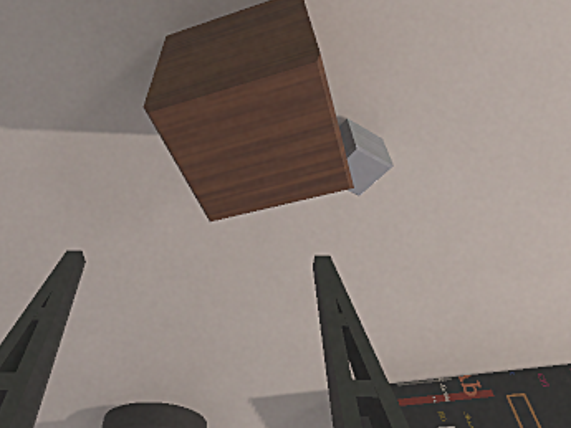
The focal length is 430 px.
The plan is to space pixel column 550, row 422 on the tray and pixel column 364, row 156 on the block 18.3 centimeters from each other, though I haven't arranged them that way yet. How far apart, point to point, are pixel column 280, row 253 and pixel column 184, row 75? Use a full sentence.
A straight line from pixel column 280, row 253 to pixel column 184, row 75 would be 13.6 centimeters long.
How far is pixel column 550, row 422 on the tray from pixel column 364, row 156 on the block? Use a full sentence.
A string stretched from pixel column 550, row 422 on the tray to pixel column 364, row 156 on the block would measure 26.5 centimeters.
